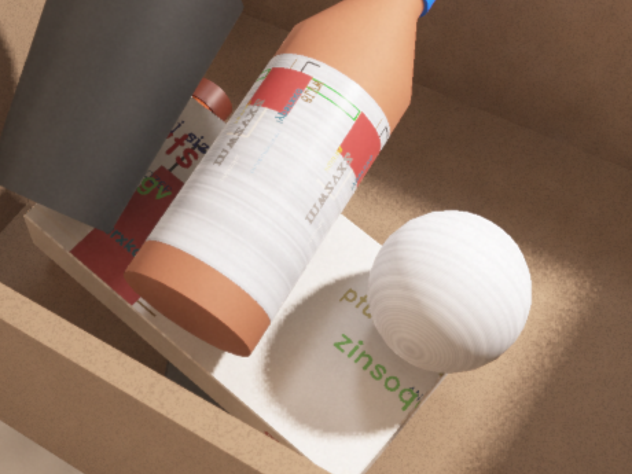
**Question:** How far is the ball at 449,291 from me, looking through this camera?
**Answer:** Around 41.7 cm.

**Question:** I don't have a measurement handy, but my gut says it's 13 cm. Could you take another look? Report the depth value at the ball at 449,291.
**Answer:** Roughly 41.7 cm.

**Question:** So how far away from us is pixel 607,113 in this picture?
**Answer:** It's 56.7 cm away.

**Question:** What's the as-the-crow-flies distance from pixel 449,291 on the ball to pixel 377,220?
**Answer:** Around 17.4 cm, point to point.

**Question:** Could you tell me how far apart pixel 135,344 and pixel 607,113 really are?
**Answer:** About 27.1 cm.

